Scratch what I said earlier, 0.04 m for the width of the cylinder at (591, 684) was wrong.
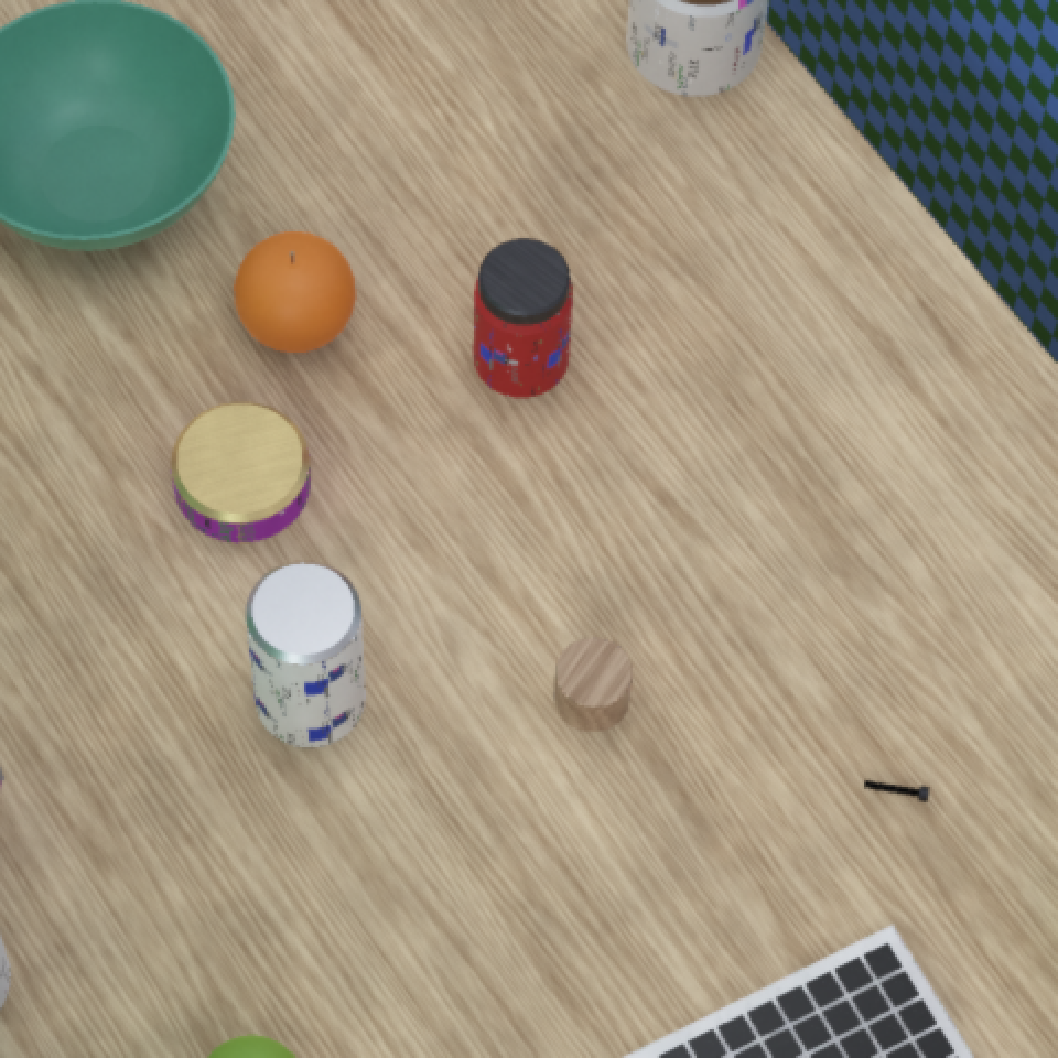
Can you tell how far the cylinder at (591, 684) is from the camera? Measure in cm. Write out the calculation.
Physical span ≈ 4.5 cm
Opposite edges: (554, 684), (631, 684)
Apparent span = 631 - 554 = 77 px
Focal length ≈ 3370 px
Distance = focal length · physical span / apparent span = 3370 · 4.5 / 77 = 196.9 cm
